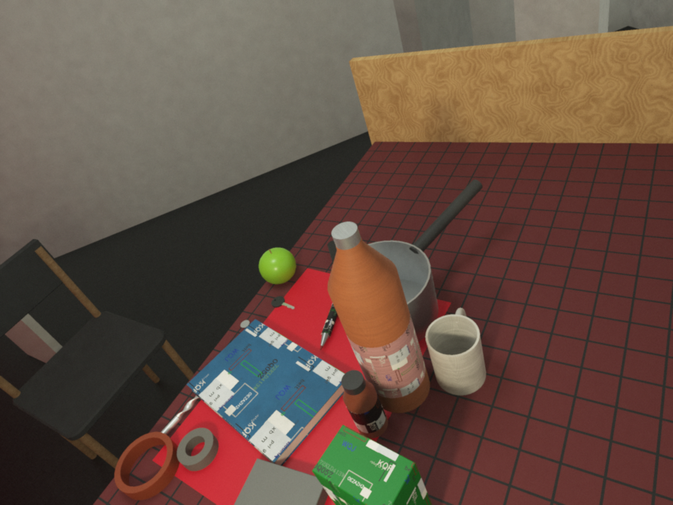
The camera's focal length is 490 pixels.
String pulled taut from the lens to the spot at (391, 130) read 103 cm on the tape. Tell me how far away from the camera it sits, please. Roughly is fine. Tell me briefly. You said it's 103 cm.
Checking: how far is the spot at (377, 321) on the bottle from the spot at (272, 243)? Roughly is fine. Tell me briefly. It comes to 181 cm.
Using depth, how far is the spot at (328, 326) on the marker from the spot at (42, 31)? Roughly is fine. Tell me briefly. 219 cm
